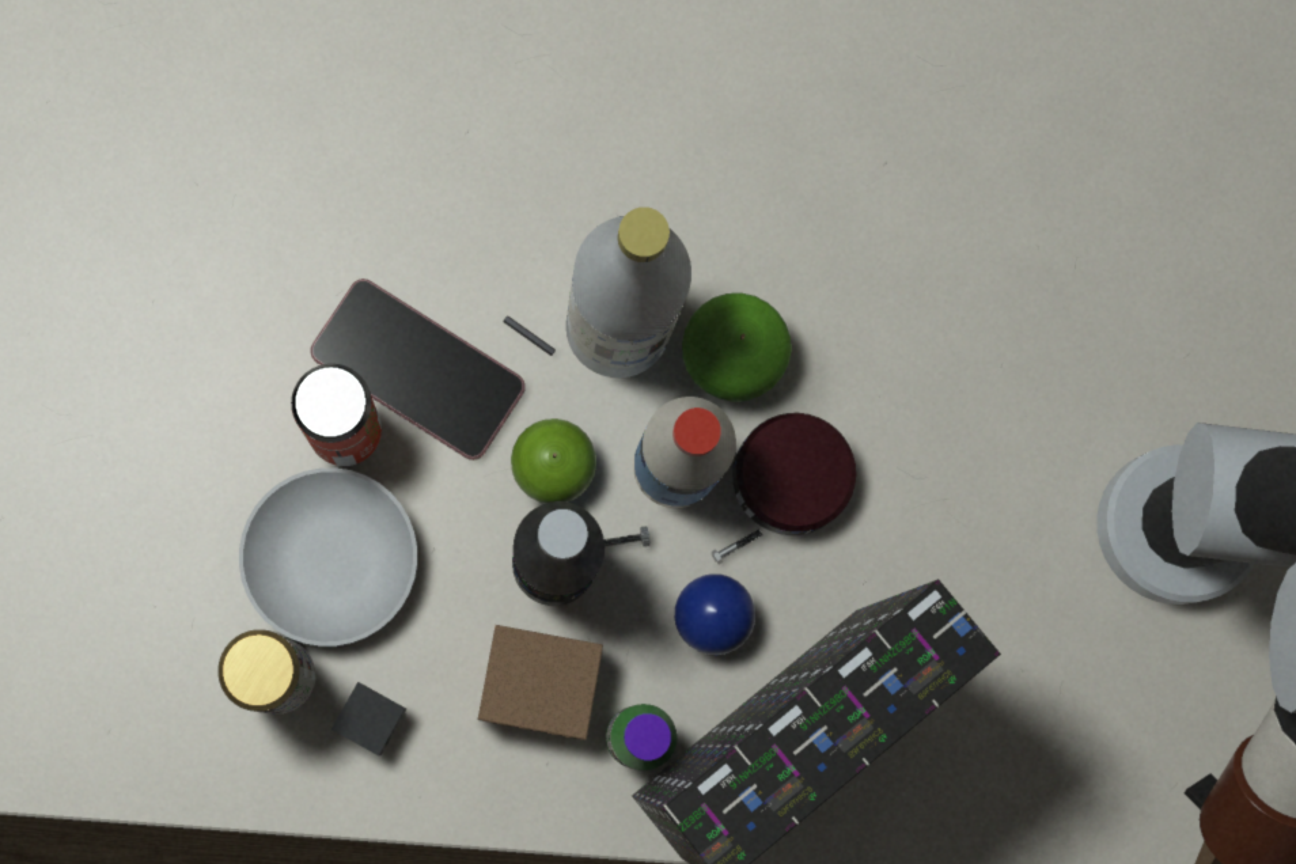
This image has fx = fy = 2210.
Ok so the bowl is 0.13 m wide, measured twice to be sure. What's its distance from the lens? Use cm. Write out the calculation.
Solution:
Physical span ≈ 13.0 cm (from the question)
Endpoints: (239, 556), (416, 556)
Span in pixels = 416 - 239 = 177 px
Distance from the camera = focal length * physical span / span in pixels = 2210 * 13.0 / 177 = 162.3 cm
